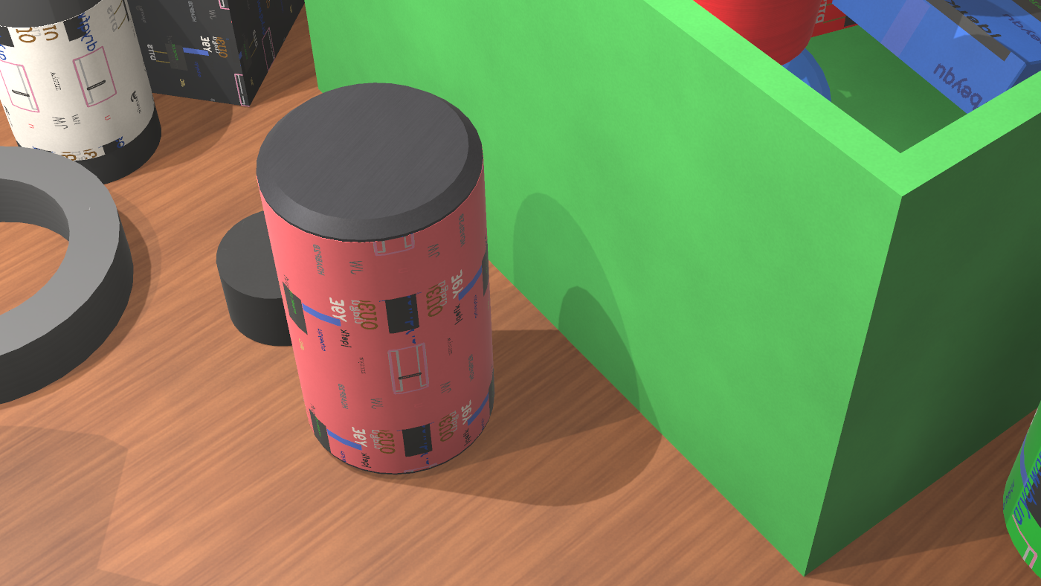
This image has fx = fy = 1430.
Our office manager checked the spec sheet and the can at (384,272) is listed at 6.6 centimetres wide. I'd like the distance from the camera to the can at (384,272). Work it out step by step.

True size ≈ 6.6 cm (from the question)
Edge pixels: (283, 299), (488, 256)
Apparent size = √((488 − 283)² + (299 − 256)²) = 209 px
Distance = focal length × true size ÷ apparent size = 1430 × 6.6 ÷ 209 = 45.2 cm
